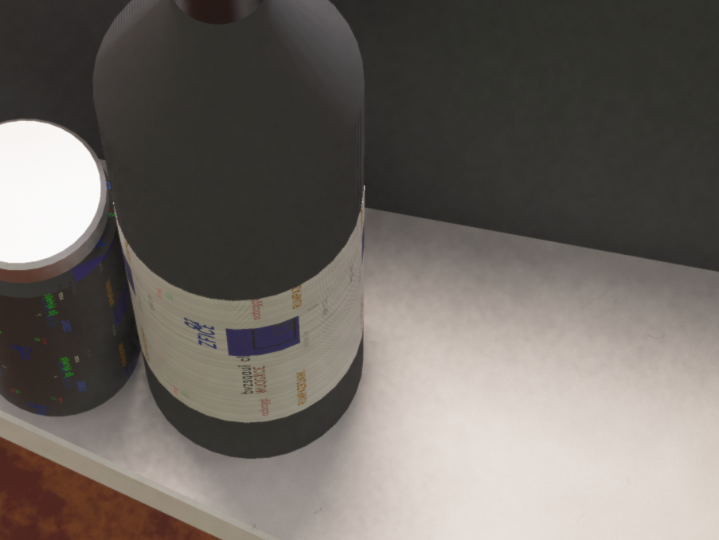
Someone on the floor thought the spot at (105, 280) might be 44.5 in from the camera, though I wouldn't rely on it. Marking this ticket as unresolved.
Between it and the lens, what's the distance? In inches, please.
38.8 in
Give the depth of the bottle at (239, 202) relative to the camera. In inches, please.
33.7 in
